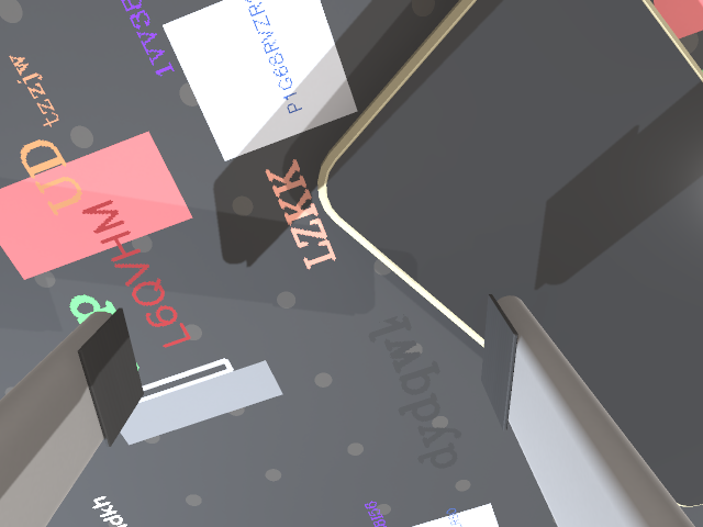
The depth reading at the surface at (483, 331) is 11.7 cm.
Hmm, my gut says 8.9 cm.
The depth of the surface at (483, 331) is 11.7 cm.
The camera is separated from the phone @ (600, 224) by 10.8 cm.
